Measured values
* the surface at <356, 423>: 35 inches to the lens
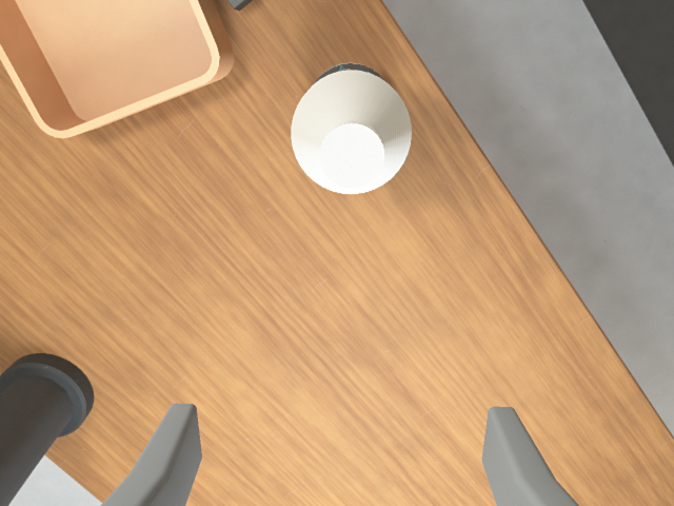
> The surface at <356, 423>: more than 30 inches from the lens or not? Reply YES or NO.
YES
